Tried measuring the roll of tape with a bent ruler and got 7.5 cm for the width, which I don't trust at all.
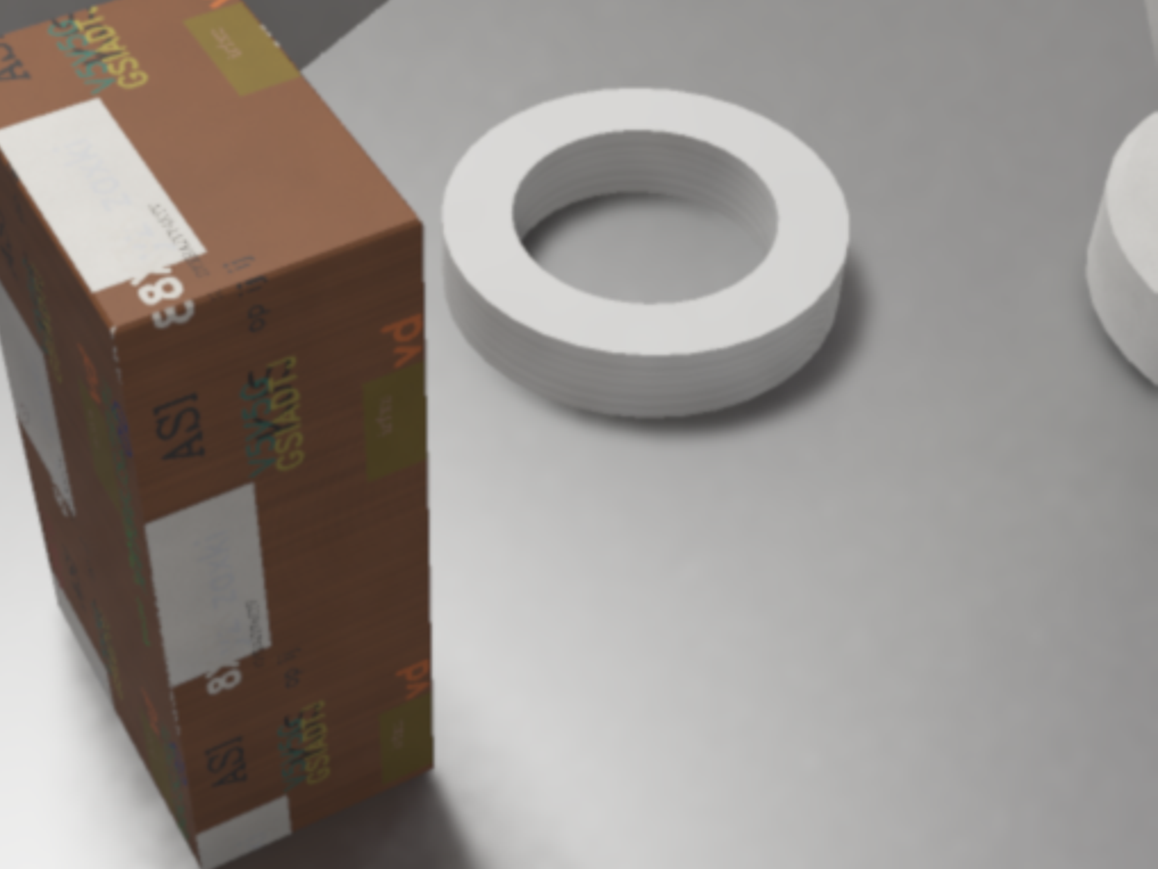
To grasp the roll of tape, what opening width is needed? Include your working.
Depth ≈ 60.9 cm
Opposite edges: (444, 253), (845, 253)
Apparent size = 845 - 444 = 401 px
Focal length ≈ 2180 px
True size = depth · apparent size / focal length = 60.9 · 401 / 2180 = 11.2 cm
